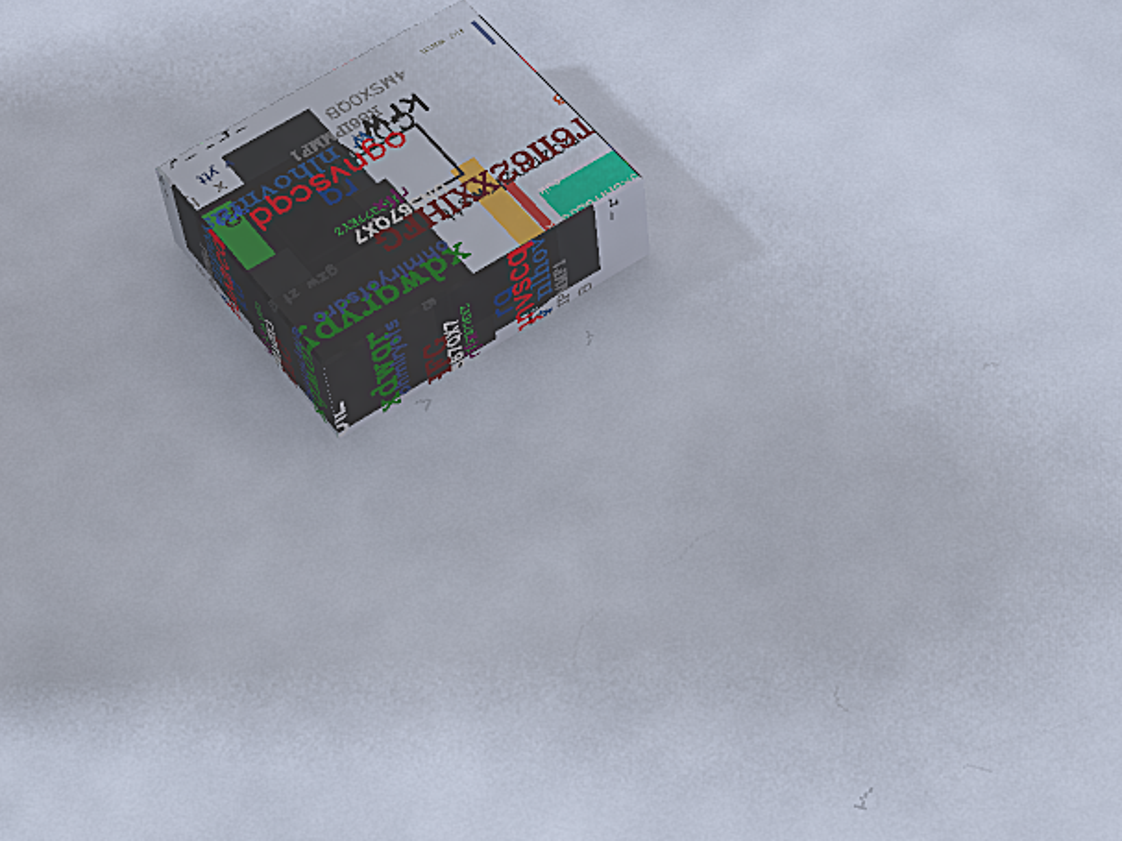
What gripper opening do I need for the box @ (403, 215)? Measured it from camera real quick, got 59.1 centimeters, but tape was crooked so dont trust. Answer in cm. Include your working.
Distance ≈ 67.9 cm
Edge pixels: (234, 311), (572, 109)
Span in the image = √((572 - 234)² + (311 - 109)²) = 394 px
Focal length ≈ 3010 px
Physical span = distance · span in the image / focal length = 67.9 · 394 / 3010 = 8.9 cm
